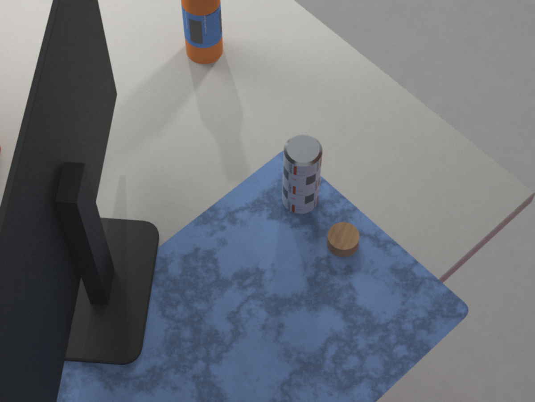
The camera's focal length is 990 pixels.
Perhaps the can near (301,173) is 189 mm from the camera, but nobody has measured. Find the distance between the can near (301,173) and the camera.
approximately 1356 mm
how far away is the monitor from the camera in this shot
approximately 1175 mm
